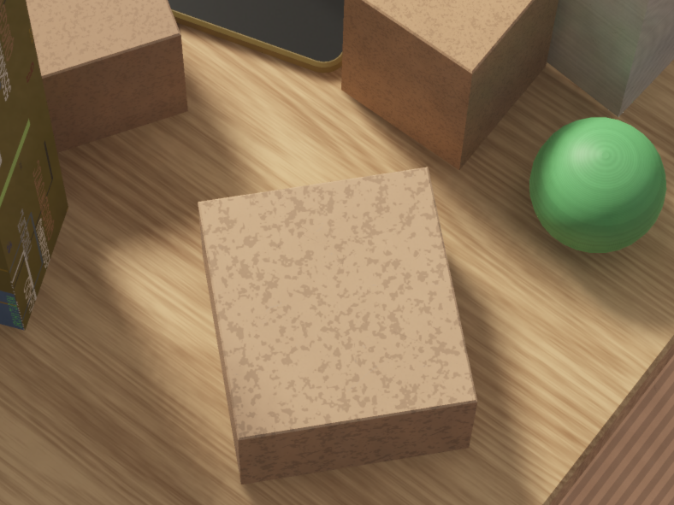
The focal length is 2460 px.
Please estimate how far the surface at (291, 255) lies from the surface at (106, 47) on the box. 11.6 cm
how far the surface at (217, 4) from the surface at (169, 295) 13.7 cm
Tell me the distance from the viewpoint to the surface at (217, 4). 108.1 cm
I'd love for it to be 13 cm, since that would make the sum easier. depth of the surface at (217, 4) 108.1 cm
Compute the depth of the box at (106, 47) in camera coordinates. 100.2 cm
